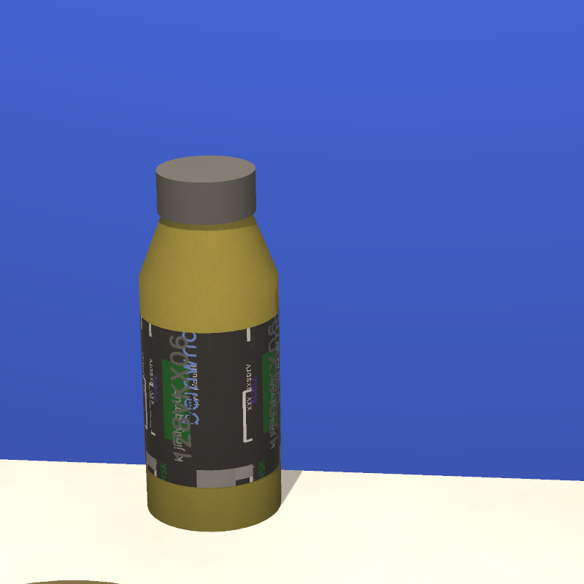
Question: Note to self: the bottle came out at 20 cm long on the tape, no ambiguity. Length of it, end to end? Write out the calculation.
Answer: Physical size ≈ 20.0 cm (from the question)
So the length is 20.0 cm.
